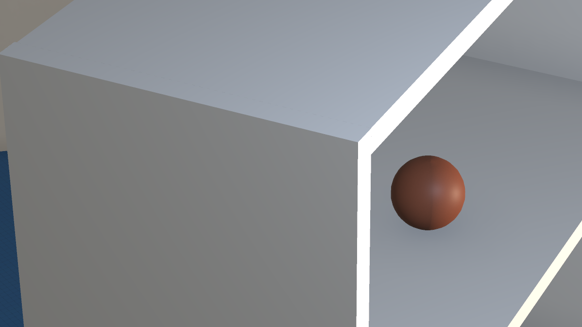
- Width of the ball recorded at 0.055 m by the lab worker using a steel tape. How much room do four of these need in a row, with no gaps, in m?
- 0.22 m
